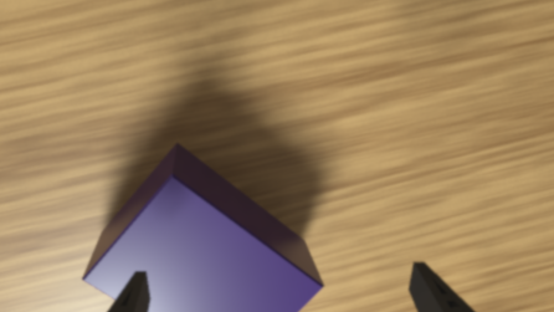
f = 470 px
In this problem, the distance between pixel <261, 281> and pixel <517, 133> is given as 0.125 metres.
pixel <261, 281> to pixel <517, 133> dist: 0.125 metres
